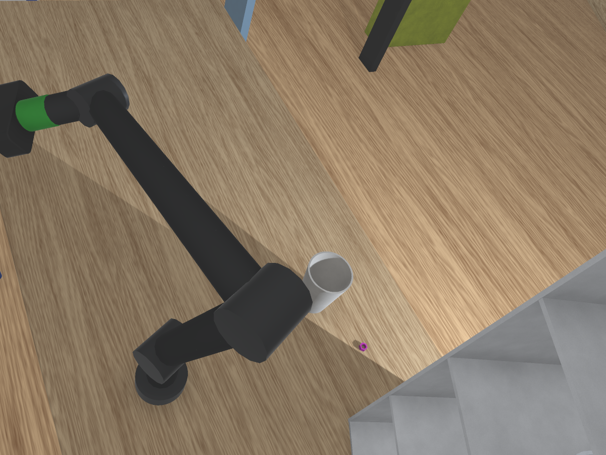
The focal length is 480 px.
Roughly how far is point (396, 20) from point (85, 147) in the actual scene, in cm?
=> 198.5 centimetres.
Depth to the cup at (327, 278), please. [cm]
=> 86.1 centimetres.
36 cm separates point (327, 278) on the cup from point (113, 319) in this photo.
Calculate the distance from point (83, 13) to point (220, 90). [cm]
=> 37.1 centimetres.
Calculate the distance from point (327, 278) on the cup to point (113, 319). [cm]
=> 36 centimetres.
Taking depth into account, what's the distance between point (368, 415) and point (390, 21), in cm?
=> 219.8 centimetres.
